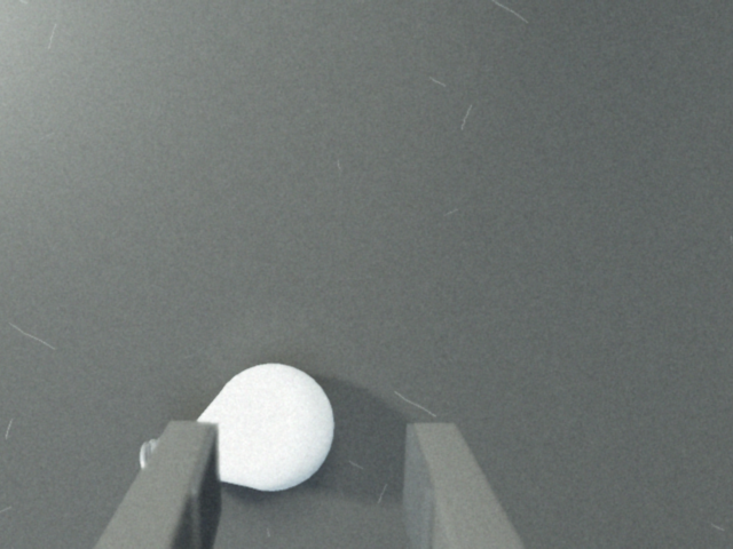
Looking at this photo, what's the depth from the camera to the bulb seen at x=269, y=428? I'd say 27.4 cm.
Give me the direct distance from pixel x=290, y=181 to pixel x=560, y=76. It comes to 13.1 cm.
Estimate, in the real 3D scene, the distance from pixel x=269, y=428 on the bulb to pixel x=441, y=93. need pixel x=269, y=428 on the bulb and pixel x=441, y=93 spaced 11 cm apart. It's about 16.6 cm.
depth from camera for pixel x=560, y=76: Roughly 30.9 cm.
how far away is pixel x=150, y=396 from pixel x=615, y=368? Straight line: 22.7 cm.
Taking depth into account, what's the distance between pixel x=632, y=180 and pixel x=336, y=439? About 18.7 cm, straight-line.
